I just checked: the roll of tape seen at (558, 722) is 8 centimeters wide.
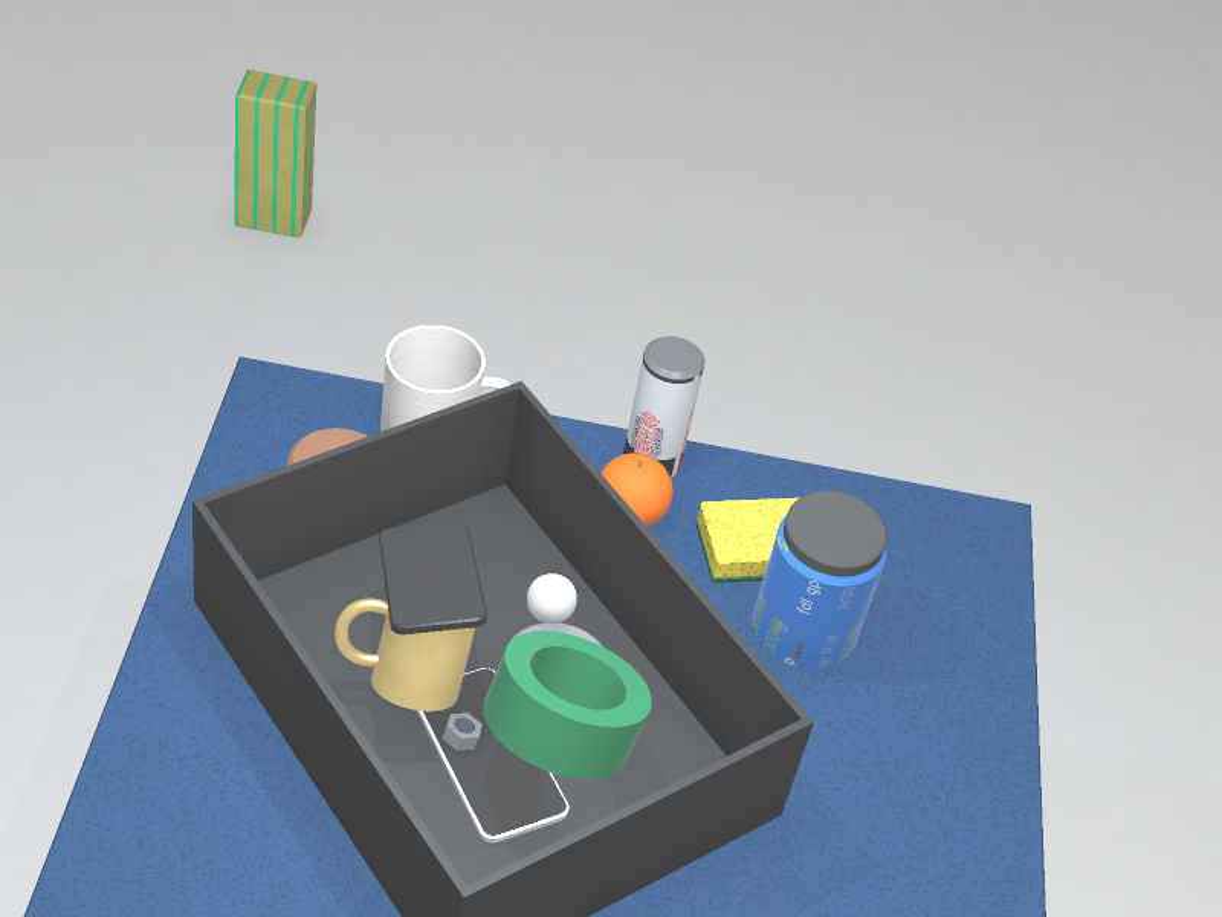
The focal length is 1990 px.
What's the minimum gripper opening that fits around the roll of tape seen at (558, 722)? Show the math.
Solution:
Actual size ~ 8.0 cm (your figure)
There's nothing to calculate: the width is 8.0 cm.
